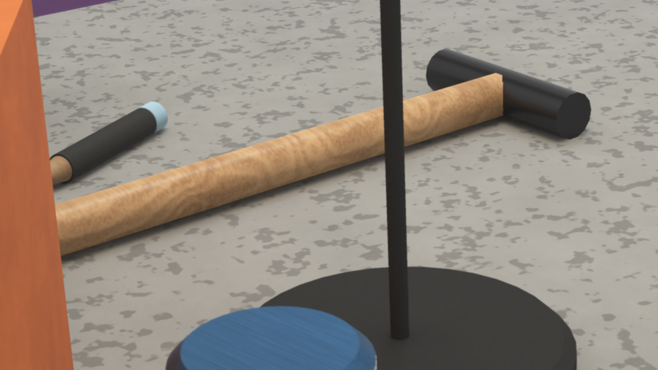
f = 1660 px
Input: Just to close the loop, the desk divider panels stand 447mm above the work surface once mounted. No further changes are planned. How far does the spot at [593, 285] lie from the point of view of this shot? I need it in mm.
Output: Depth: 744mm.
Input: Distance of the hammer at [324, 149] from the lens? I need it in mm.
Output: Maybe 866mm.
